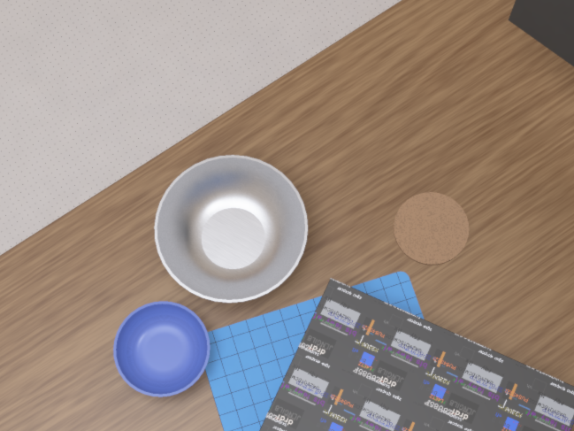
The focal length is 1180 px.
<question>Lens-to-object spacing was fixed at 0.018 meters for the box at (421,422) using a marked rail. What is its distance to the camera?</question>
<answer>Roughly 1.28 meters. The 0.018 meters figure must have the wrong number or unit.</answer>
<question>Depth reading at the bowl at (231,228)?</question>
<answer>It's about 1.4 meters away.</answer>
